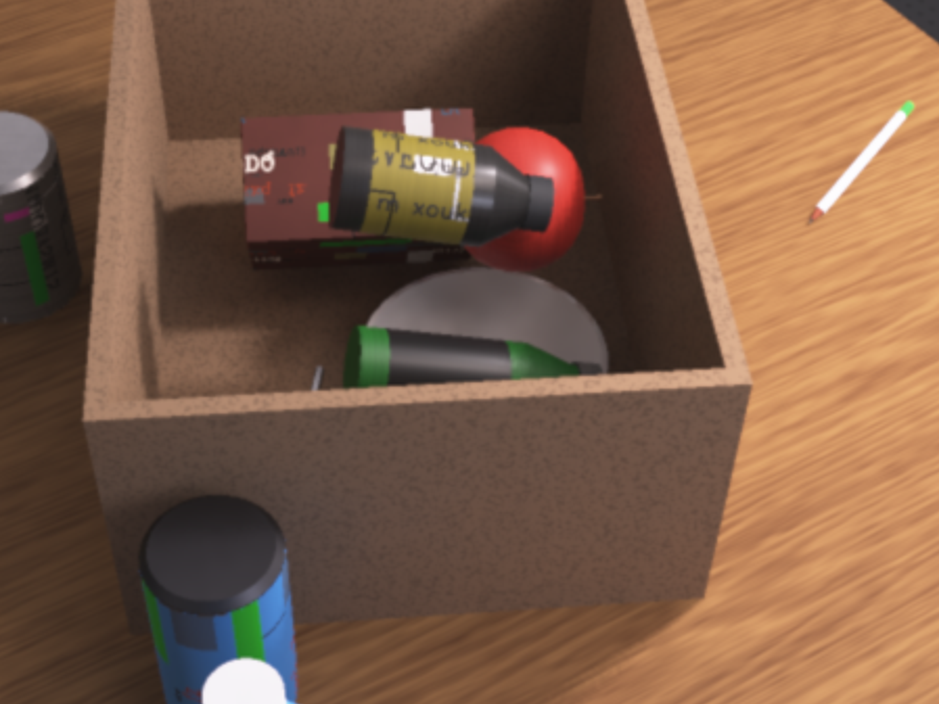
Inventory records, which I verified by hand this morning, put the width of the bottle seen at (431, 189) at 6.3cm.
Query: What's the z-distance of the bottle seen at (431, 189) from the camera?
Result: 103.8cm
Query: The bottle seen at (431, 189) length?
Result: 14.3cm
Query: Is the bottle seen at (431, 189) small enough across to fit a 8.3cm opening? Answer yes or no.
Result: Yes
